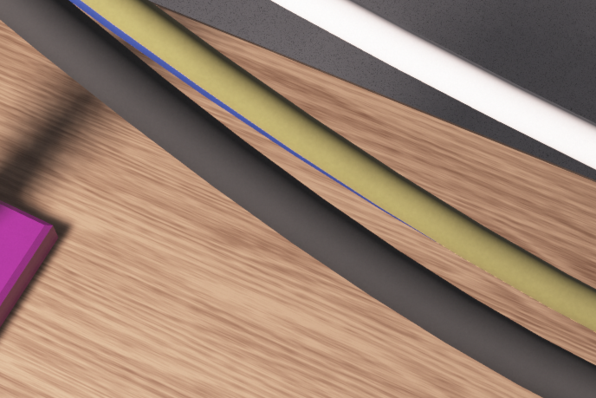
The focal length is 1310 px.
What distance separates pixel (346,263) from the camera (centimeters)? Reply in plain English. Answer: Estimated at 28.3 cm.
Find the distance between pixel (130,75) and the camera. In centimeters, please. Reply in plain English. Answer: Pixel (130,75) sits about 26.6 cm away.
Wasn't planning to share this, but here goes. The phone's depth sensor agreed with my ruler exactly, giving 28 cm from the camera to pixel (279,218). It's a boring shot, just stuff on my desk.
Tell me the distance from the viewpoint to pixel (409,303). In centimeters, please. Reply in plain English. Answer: The depth is 28.6 cm.
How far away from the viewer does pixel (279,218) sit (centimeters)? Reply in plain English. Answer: 28 cm, as you mentioned.
